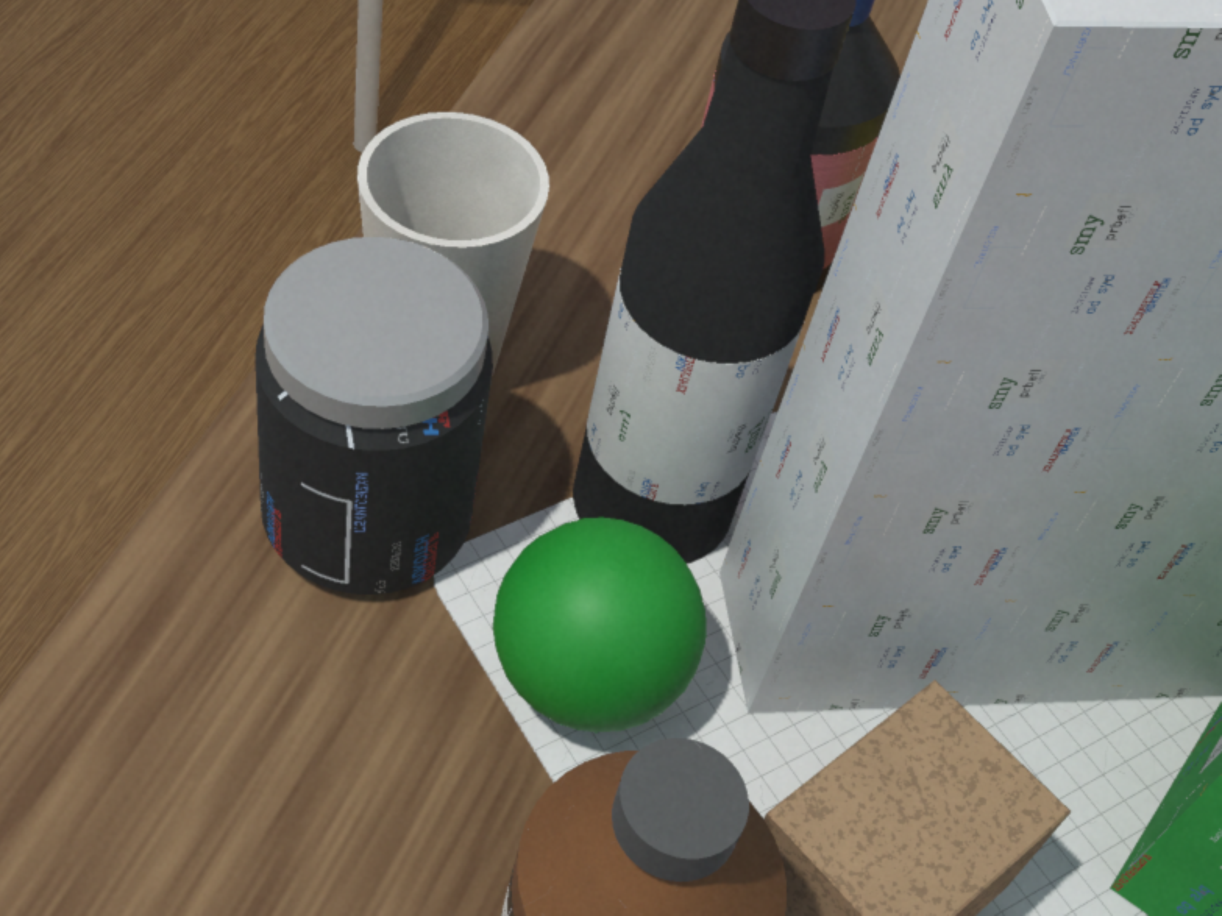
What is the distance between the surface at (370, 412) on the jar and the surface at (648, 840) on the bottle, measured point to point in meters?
0.172m
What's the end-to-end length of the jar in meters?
0.123m
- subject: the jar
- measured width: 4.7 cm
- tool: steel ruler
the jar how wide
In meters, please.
0.047m
